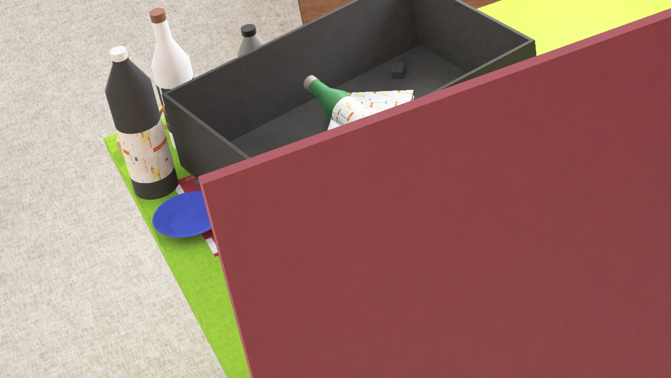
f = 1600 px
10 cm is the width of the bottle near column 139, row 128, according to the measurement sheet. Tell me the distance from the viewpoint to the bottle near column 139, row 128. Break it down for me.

Physical size ≈ 10.0 cm (given)
Edges: (116, 128), (160, 116)
Size in pixels = √((160 − 116)² + (128 − 116)²) = 46 px
Depth = focal length × physical size ÷ size in pixels = 1600 × 10.0 ÷ 46 = 347.8 cm
